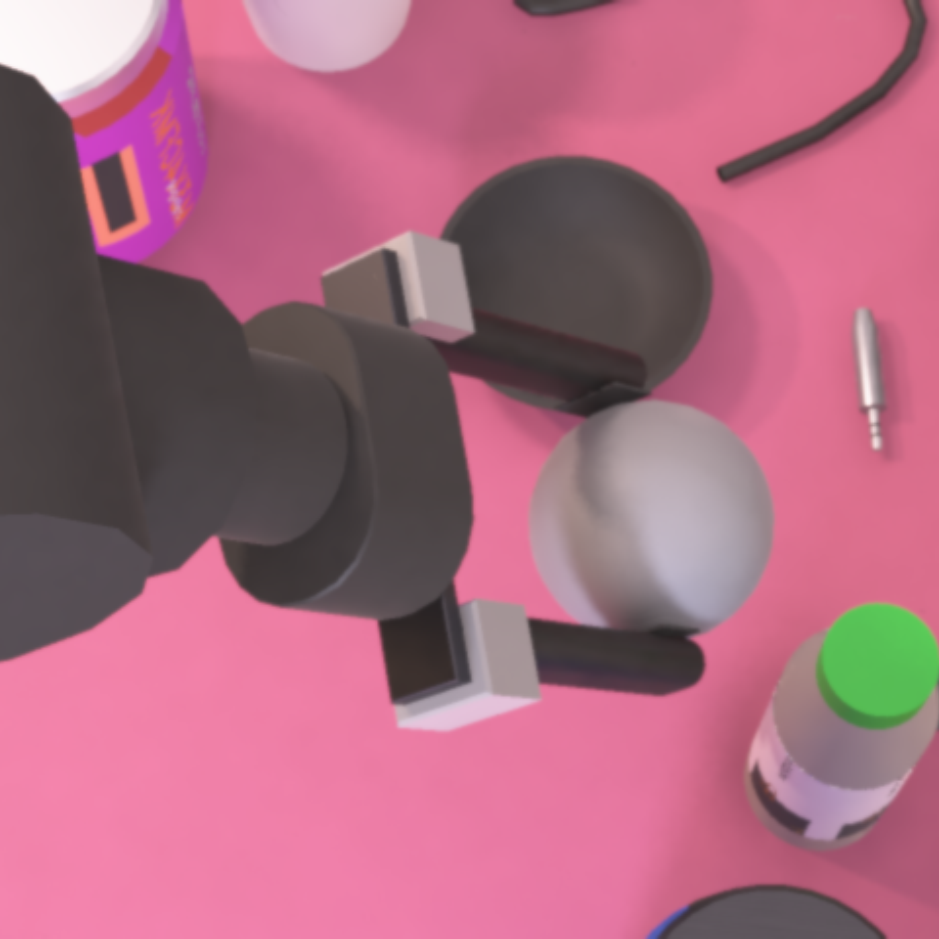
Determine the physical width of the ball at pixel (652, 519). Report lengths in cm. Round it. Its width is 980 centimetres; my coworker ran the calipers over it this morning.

Roughly 7 centimetres. The 980 centimetres figure must have the wrong number or unit.

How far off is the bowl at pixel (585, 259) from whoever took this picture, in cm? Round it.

84 centimetres.

